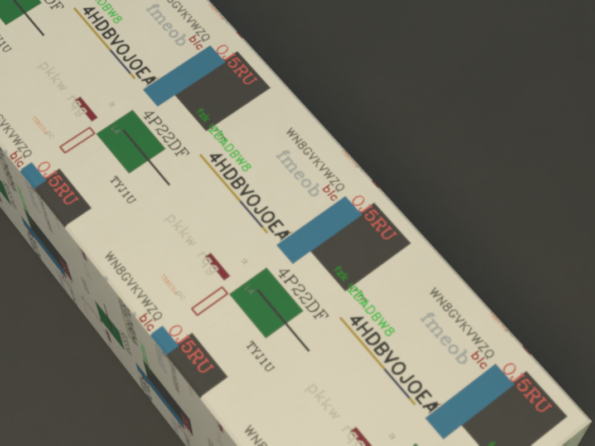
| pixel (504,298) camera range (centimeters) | 45 |
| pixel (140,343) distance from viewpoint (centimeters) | 38 |
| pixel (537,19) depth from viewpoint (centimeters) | 49 |
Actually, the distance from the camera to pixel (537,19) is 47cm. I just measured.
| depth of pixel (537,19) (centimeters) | 47 |
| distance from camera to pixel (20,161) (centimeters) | 37 |
